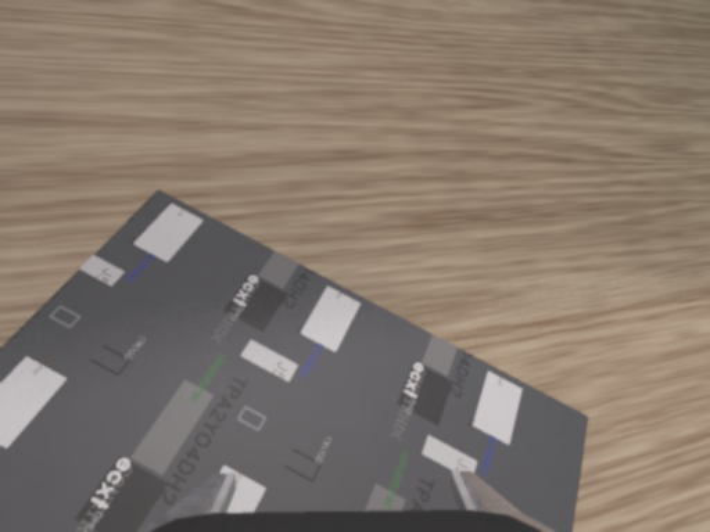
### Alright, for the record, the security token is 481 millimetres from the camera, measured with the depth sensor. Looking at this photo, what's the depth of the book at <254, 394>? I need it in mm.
154

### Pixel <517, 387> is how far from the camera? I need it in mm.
177

